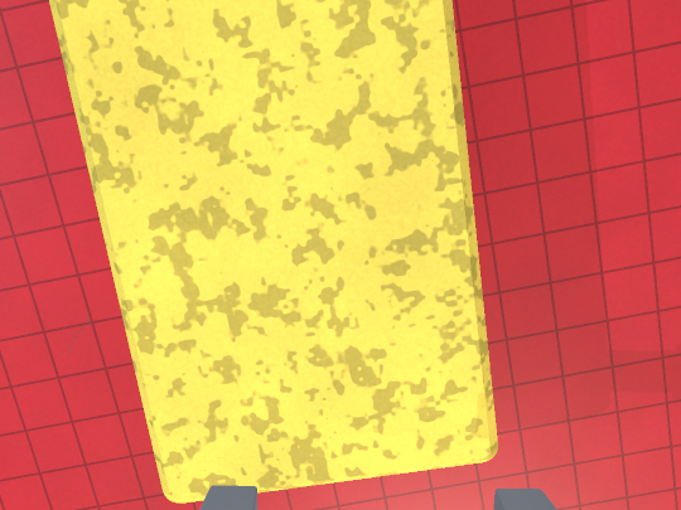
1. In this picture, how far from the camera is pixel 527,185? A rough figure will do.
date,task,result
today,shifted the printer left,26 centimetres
17 centimetres.
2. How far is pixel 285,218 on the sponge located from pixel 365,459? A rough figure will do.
5 centimetres.
